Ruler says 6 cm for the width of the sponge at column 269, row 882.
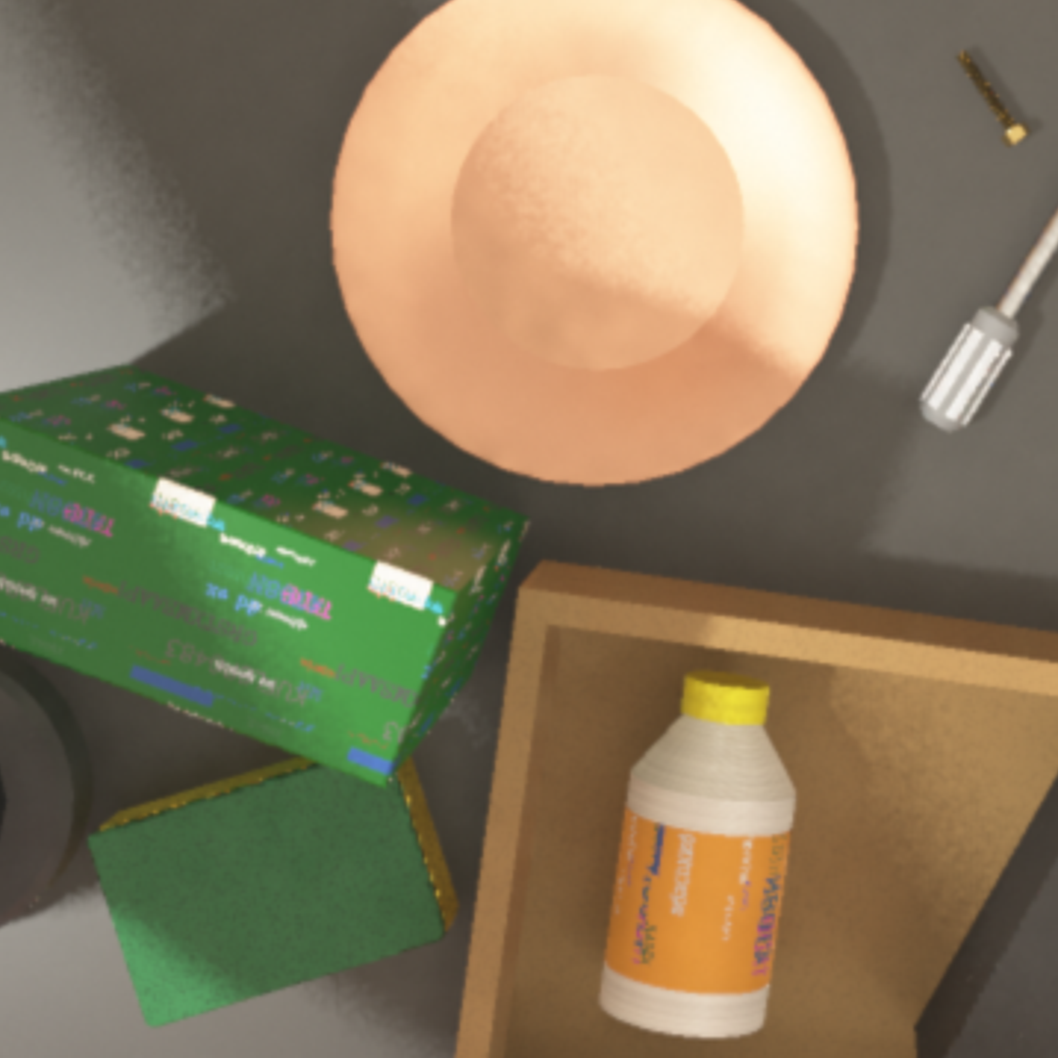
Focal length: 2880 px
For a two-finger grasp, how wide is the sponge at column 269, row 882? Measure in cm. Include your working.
Real size ~ 6.0 cm (given)
There's nothing to calculate: the width is 6.0 cm.
